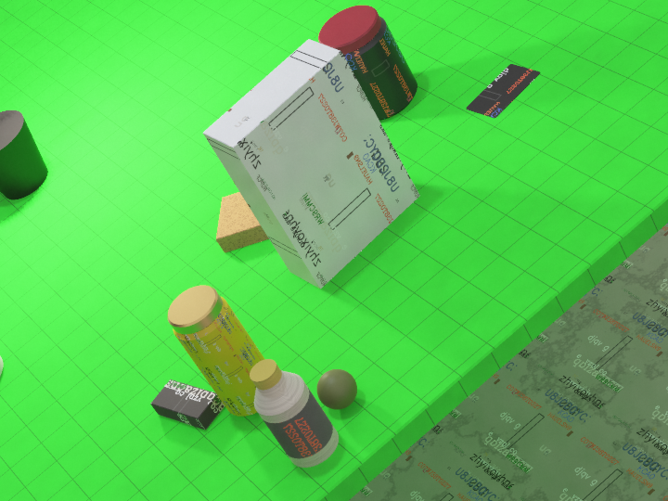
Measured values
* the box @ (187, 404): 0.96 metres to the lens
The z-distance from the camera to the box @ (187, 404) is 0.96 metres.
